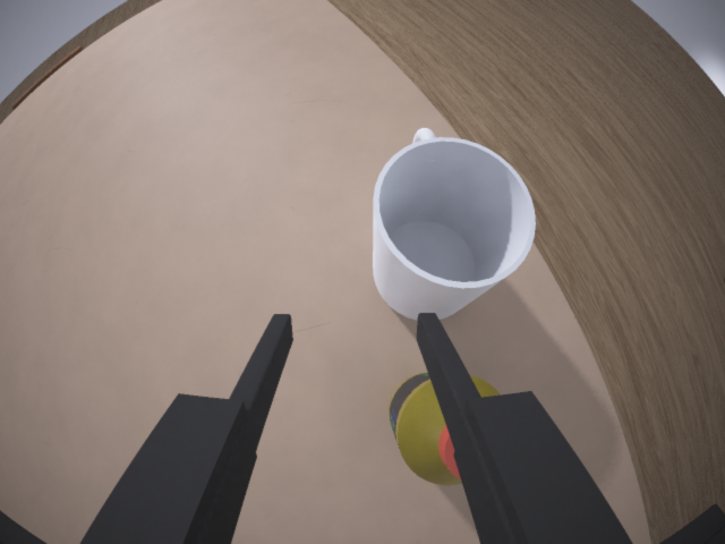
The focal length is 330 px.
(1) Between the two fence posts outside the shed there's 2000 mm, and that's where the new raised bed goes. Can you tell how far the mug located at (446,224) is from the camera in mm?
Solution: 281 mm
